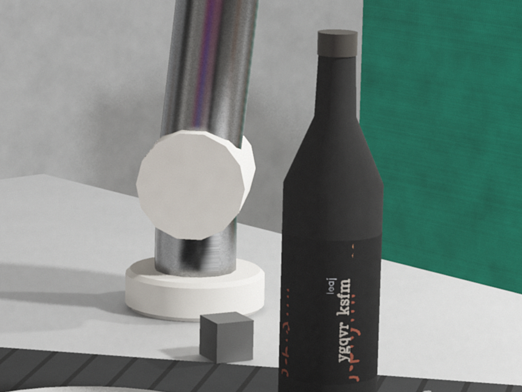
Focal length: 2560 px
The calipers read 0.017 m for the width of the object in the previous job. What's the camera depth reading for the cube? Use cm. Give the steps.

Real size ~ 4.6 cm
Opposite edges: (200, 336), (253, 337)
Size in pixels = sqrt((253 - 200)**2 + (337 - 336)**2) = 53 px
Depth = focal length * real size / size in pixels = 2560 * 4.6 / 53 = 222.2 cm
